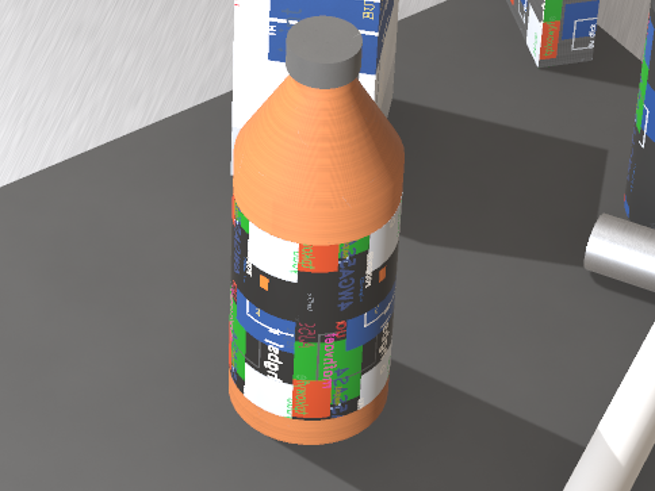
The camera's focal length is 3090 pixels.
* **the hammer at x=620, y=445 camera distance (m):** 1.29
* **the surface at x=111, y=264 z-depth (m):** 1.4
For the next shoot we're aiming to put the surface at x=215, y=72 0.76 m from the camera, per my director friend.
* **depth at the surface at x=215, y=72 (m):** 1.5
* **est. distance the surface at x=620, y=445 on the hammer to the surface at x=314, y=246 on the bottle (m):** 0.16
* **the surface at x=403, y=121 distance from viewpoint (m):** 1.48
